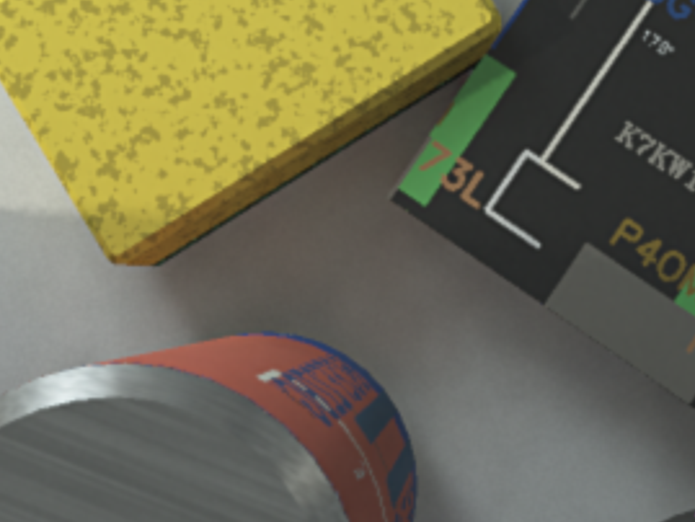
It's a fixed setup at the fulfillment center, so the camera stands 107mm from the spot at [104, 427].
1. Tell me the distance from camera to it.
107mm
